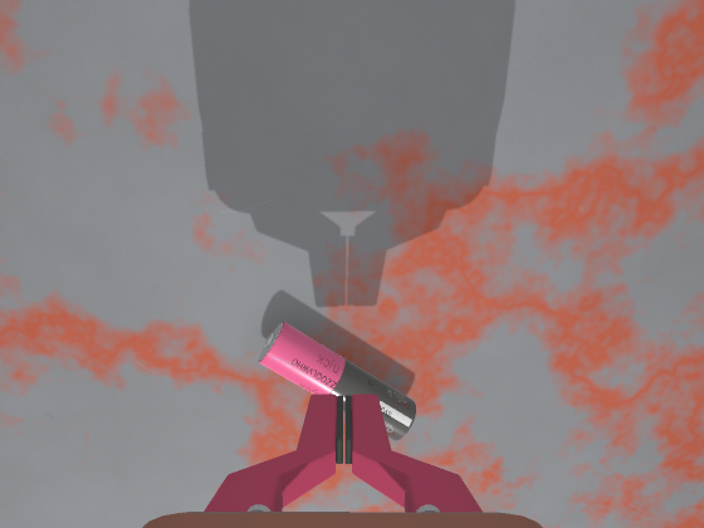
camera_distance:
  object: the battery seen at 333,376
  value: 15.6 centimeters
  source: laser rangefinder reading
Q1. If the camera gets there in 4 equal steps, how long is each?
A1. It works out to 3.9 centimeters.

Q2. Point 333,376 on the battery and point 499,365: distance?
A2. The vector from point 333,376 on the battery to point 499,365 has a length of 7.3 centimeters.

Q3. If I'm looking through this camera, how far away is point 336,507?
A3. Point 336,507 has a depth from the camera of 19.7 centimeters.

